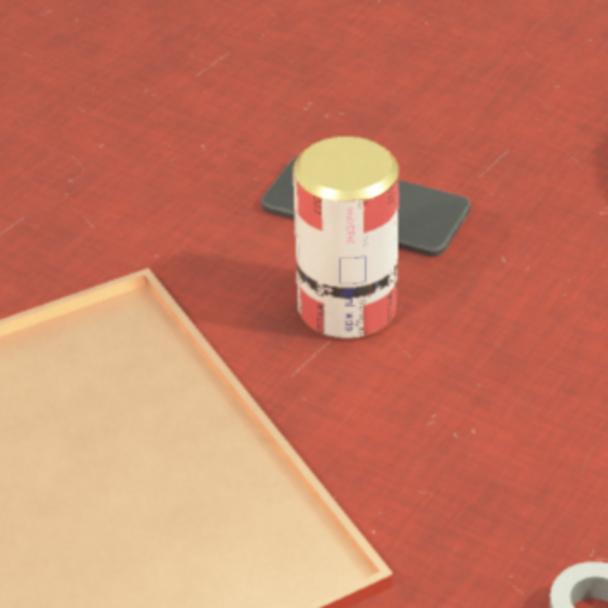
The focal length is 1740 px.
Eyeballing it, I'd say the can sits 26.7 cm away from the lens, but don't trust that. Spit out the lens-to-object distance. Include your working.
Real span ≈ 6.3 cm
Endpoints: (297, 238), (396, 238)
Span in the image = 396 - 297 = 99 px
Distance from the camera = focal length × real span / span in the image = 1740 × 6.3 / 99 = 110.7 cm
